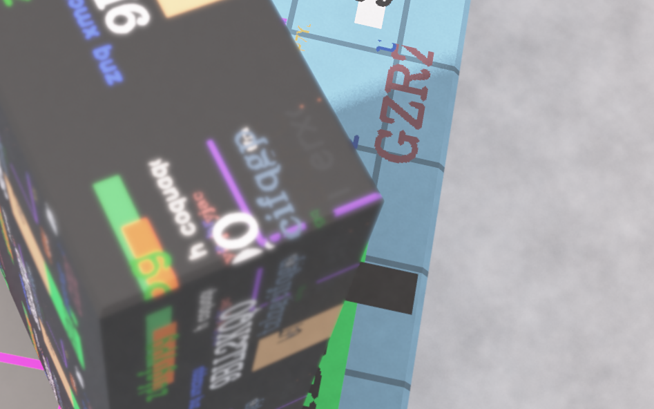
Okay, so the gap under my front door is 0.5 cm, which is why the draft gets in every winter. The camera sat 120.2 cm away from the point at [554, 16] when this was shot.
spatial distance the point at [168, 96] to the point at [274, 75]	1.4 cm
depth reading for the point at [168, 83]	16.2 cm
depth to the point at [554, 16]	120.2 cm
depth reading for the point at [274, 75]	16.4 cm
